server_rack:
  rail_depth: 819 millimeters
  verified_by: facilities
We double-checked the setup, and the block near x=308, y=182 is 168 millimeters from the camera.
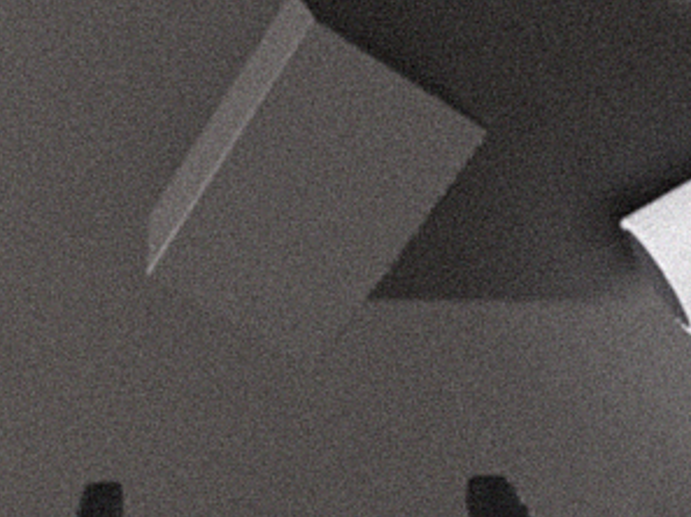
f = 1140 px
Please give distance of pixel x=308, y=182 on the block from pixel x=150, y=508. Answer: 83 millimeters
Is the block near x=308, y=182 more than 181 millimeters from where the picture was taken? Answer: no
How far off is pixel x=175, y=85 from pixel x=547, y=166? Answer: 66 millimeters
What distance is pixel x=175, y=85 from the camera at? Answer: 187 millimeters
